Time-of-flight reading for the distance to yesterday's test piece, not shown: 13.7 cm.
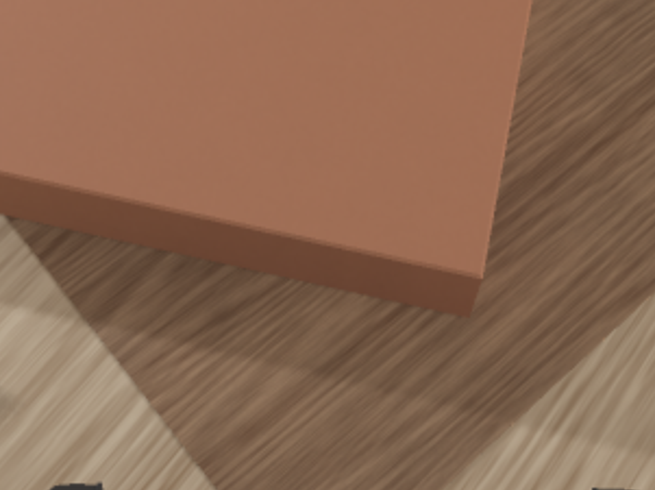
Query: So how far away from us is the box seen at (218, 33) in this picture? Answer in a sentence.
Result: The camera is separated from the box seen at (218, 33) by 27.2 cm.
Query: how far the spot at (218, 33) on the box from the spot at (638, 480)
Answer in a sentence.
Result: The vector from the spot at (218, 33) on the box to the spot at (638, 480) has a length of 16.2 cm.
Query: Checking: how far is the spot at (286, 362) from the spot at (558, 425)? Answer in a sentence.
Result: As the crow flies, the spot at (286, 362) to the spot at (558, 425) is 7.2 cm.
